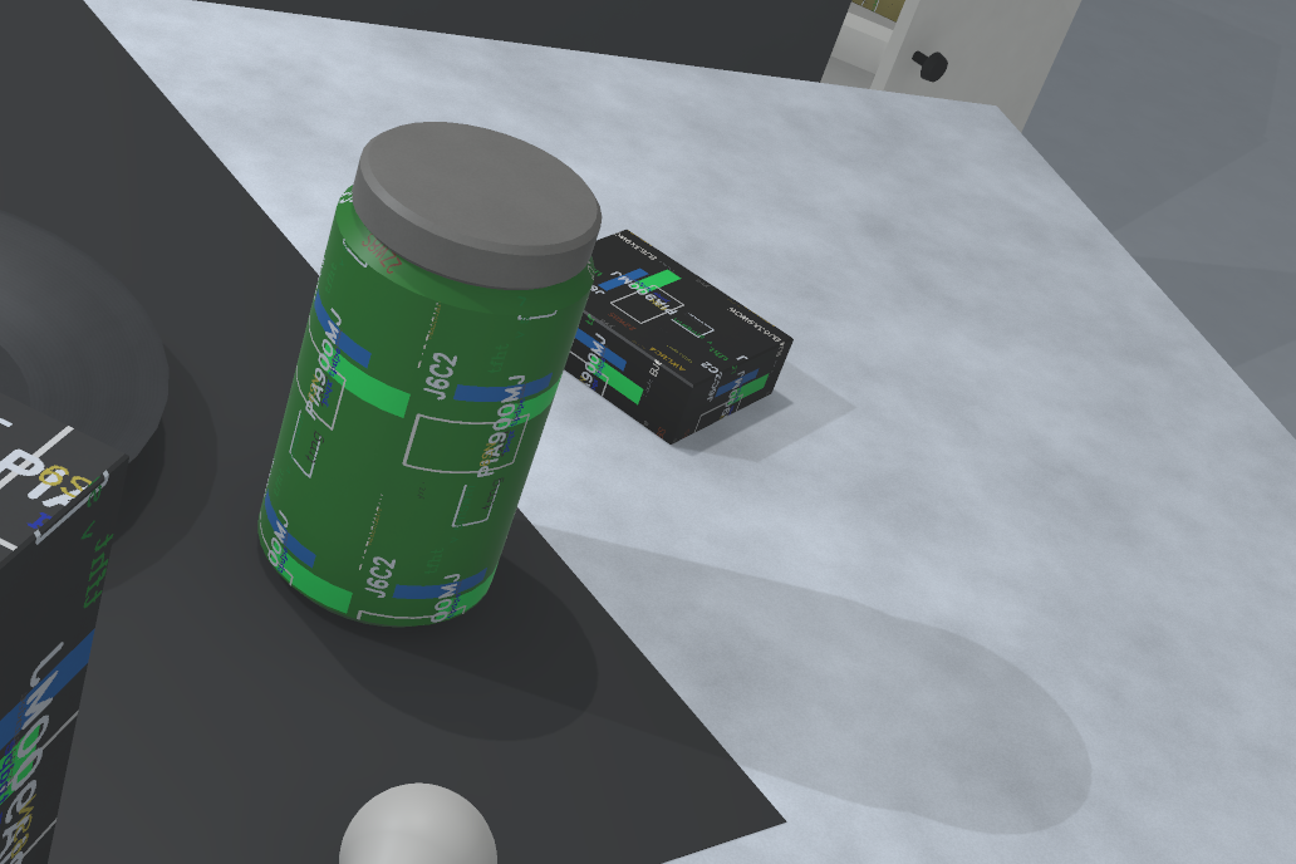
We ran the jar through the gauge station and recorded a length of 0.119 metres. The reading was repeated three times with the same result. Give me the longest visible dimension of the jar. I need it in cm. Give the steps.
True size = 11.9 cm, as given
Answer: 11.9 cm
